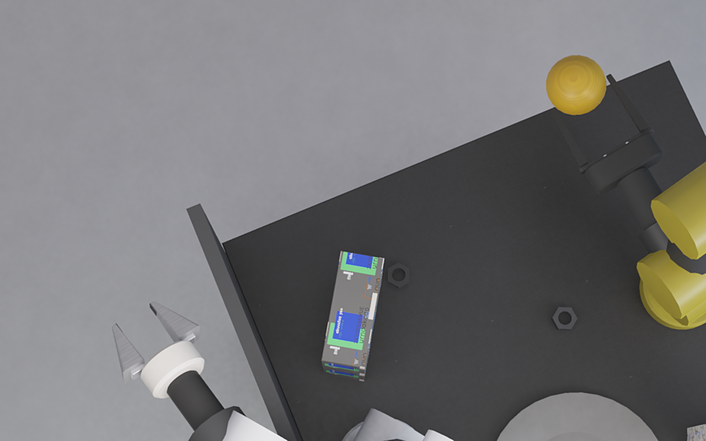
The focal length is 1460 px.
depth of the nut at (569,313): 7.1 ft
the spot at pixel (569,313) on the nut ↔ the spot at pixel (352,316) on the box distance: 1.2 ft
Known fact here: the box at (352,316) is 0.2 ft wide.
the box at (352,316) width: 0.2 ft
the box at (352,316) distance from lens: 6.5 ft
